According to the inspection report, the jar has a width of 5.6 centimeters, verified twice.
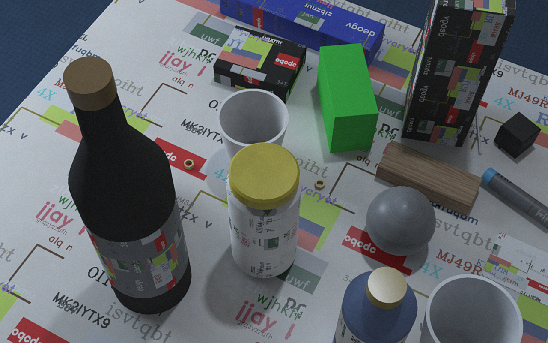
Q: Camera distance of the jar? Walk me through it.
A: Real span = 5.6 cm (your figure)
Endpoints: (228, 210), (299, 210)
Span in pixels = 299 - 228 = 71 px
Focal length ~ 720 px
Distance from the camera = focal length * real span / span in pixels = 720 * 5.6 / 71 = 56.8 cm
